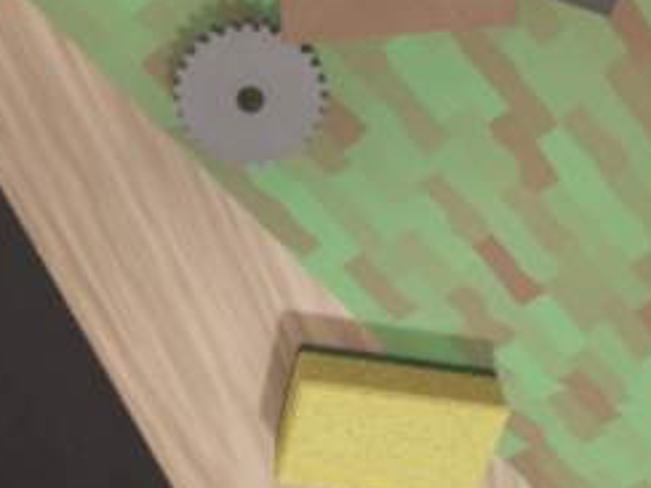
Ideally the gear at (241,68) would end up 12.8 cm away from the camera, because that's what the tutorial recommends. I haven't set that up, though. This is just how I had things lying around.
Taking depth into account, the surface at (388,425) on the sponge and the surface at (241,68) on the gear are 17 cm apart.
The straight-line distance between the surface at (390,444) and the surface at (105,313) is 14 cm.
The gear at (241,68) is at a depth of 33.4 cm.
